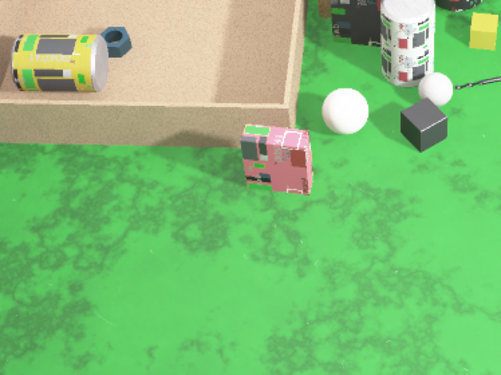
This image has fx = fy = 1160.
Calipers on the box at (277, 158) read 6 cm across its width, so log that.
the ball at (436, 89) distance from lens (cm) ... 105
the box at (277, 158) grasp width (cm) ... 6
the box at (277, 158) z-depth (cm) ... 98
